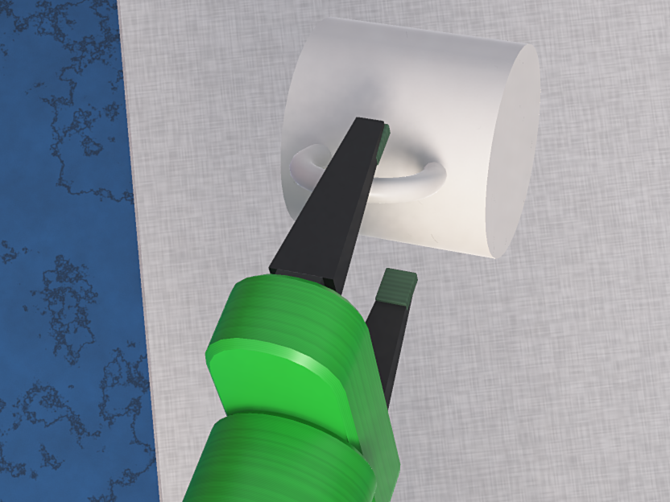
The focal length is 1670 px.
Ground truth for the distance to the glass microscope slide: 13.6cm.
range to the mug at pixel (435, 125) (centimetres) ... 64.9
